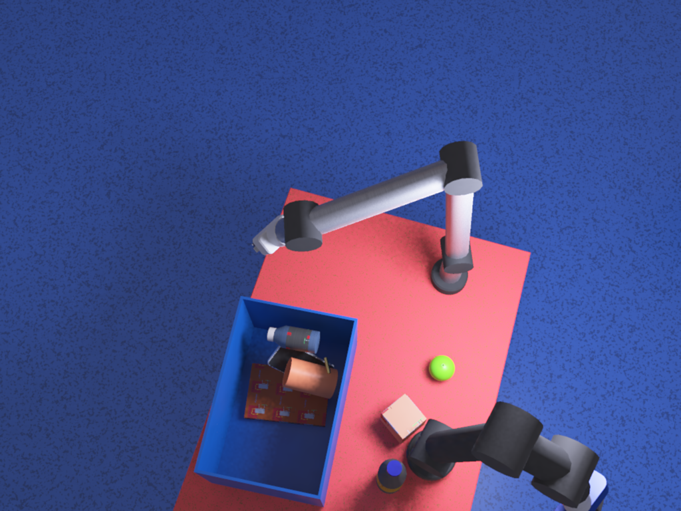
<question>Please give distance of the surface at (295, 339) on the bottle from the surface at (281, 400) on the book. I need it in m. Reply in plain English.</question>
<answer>The direct distance between the surface at (295, 339) on the bottle and the surface at (281, 400) on the book works out to 0.2 m.</answer>
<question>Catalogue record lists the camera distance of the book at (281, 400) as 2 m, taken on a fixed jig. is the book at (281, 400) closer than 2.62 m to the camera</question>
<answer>Yes.</answer>
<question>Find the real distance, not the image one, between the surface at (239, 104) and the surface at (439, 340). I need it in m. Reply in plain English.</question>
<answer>Straight-line distance, the surface at (239, 104) to the surface at (439, 340): 1.64 m.</answer>
